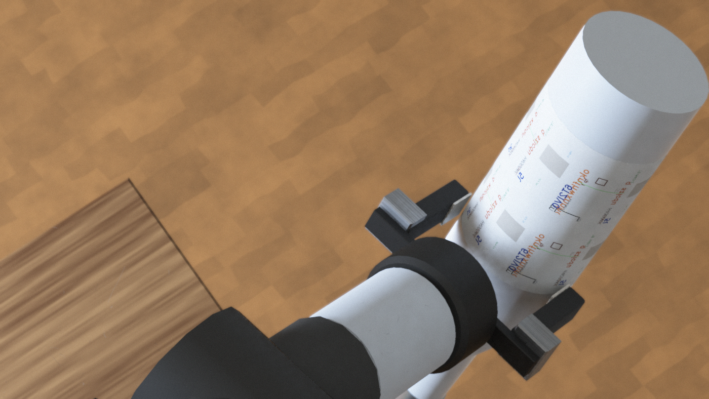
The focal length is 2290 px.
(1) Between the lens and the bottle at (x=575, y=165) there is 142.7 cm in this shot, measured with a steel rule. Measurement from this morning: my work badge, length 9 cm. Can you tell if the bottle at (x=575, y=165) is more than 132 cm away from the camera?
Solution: Yes.
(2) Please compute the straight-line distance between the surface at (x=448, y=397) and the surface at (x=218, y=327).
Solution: 163.4 cm.
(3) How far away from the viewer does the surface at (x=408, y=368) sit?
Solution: 138.1 cm.
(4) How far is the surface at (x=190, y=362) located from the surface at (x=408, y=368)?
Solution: 16 cm.
